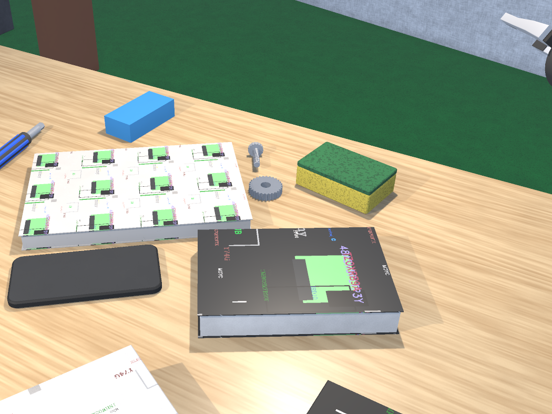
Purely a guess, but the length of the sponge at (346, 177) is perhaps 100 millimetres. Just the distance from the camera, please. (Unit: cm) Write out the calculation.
Physical size ~ 10.8 cm
Endpoints: (300, 159), (389, 194)
Size in pixels = sqrt((389 - 300)**2 + (194 - 159)**2) = 96 px
Focal length ~ 680 px
Depth = focal length * physical size / size in pixels = 680 * 10.8 / 96 = 76.5 cm
